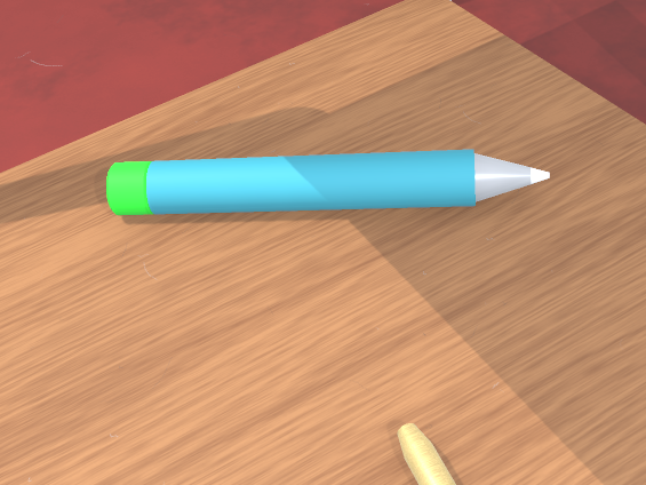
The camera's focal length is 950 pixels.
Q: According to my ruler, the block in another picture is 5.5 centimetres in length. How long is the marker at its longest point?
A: Roughly 14.1 centimetres at its longest.
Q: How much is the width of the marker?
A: roughly 1.7 centimetres
